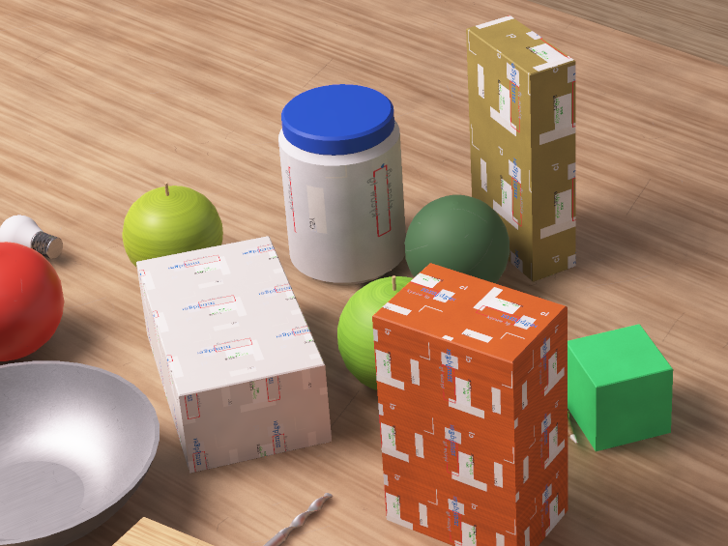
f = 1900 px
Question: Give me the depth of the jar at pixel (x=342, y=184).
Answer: 1326 millimeters.

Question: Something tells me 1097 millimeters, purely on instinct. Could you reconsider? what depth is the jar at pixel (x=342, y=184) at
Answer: 1326 millimeters.

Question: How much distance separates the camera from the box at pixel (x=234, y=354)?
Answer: 1213 millimeters.

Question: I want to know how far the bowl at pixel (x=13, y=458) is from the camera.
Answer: 1234 millimeters.

